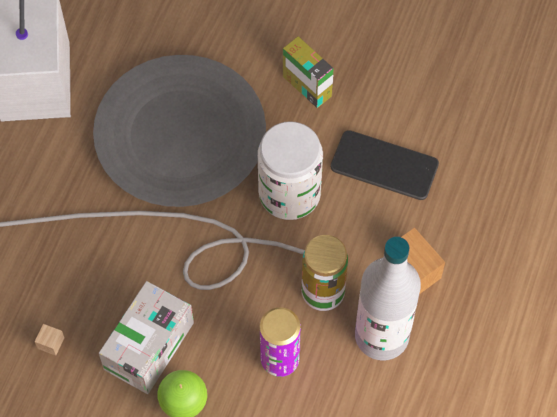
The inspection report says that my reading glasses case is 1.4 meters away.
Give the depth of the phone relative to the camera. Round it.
2.2 meters
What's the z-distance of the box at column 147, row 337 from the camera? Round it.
2 meters
